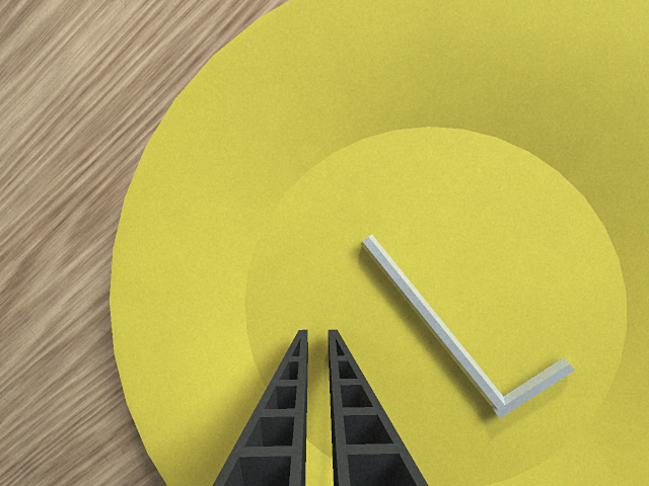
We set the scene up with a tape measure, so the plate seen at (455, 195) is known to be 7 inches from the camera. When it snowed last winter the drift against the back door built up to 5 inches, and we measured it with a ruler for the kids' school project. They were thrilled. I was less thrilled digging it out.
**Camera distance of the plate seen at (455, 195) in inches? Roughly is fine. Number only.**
7

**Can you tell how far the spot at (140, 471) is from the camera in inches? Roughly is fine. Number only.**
9

